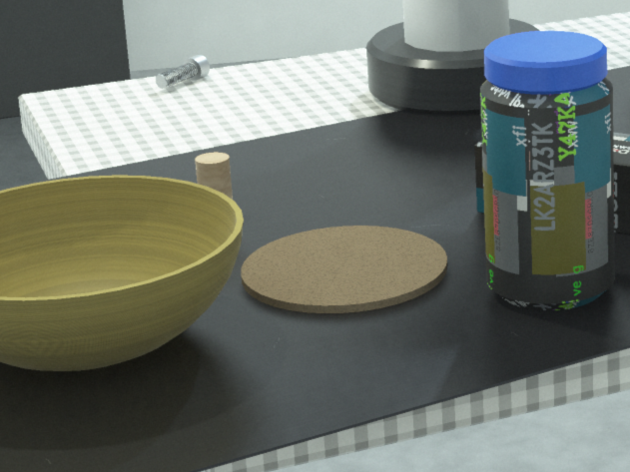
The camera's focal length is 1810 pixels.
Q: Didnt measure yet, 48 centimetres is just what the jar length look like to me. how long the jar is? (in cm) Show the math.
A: Depth ≈ 83.8 cm
Edge pixels: (545, 31), (549, 309)
Apparent size = √((549 − 545)² + (309 − 31)²) = 278 px
Actual size = depth × apparent size ÷ focal length = 83.8 × 278 ÷ 1810 = 12.9 cm
